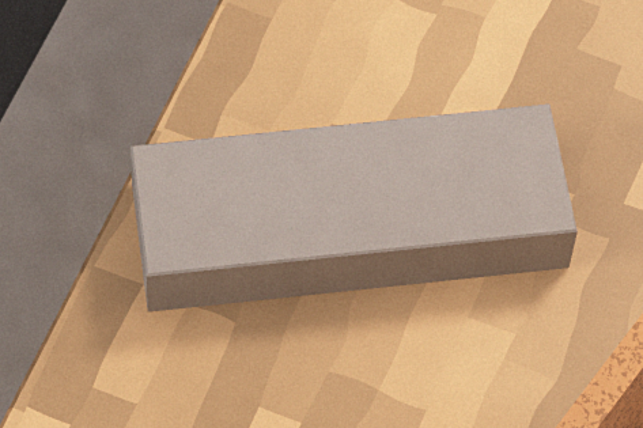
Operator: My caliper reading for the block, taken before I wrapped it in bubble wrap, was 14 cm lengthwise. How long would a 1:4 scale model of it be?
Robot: 3.5 cm
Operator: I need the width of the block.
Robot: Approximately 5.4 cm
